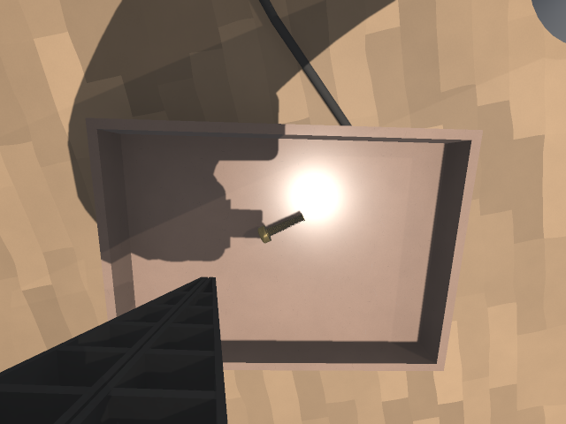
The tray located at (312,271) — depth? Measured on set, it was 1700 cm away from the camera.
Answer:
1700 cm can't be right. It looks like about 17.5 cm.
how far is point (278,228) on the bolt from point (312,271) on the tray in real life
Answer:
4.2 cm
